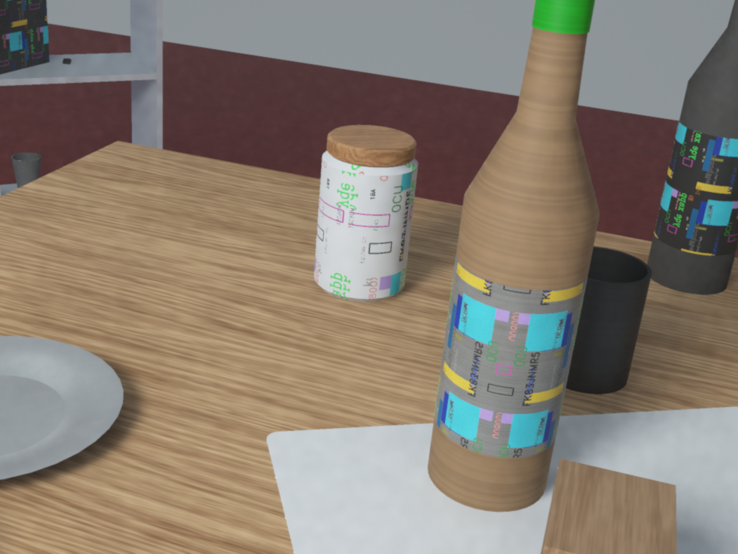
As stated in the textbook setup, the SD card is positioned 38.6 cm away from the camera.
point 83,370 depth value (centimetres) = 68.4
